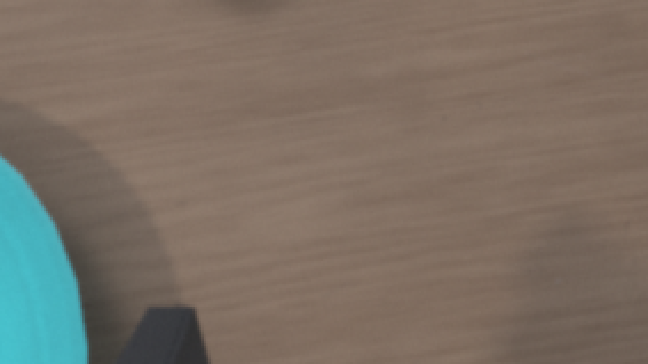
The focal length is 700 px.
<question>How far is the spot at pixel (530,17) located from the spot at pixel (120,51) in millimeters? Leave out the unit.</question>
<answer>122</answer>
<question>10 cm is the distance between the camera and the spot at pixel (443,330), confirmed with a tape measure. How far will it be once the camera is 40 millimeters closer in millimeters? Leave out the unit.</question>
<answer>60</answer>
